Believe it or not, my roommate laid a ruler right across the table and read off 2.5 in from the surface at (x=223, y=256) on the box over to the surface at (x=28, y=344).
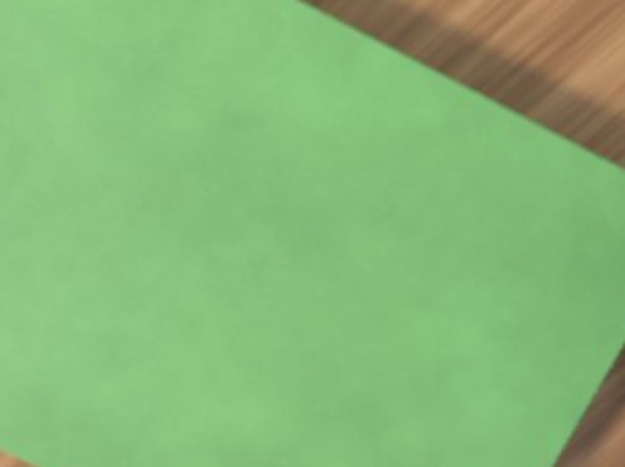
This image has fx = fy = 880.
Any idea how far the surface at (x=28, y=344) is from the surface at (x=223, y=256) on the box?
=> 2.5 in
